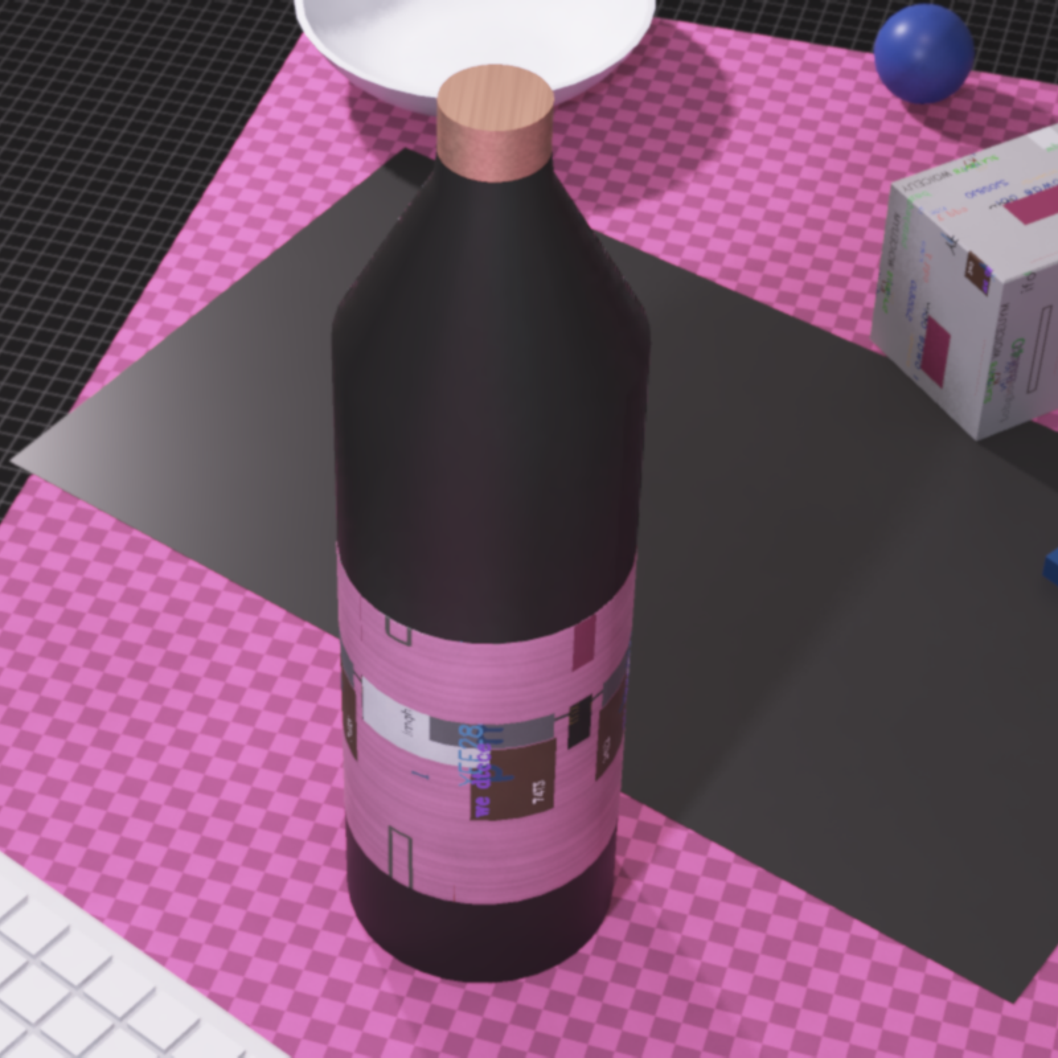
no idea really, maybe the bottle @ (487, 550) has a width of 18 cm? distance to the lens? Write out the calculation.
Physical size ≈ 8.5 cm
Endpoints: (336, 523), (638, 523)
Apparent size = 638 − 336 = 302 px
Focal length ≈ 2900 px
Depth = focal length × physical size / apparent size = 2900 × 8.5 / 302 = 81.6 cm
